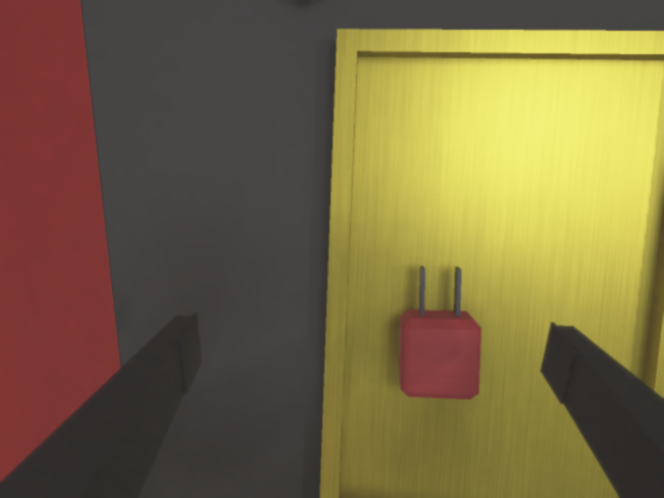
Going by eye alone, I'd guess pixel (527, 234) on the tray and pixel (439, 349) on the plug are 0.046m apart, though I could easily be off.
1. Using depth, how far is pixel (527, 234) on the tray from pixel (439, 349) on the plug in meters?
0.055m
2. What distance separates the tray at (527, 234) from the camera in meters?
0.18m
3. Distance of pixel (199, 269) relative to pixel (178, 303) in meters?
0.017m
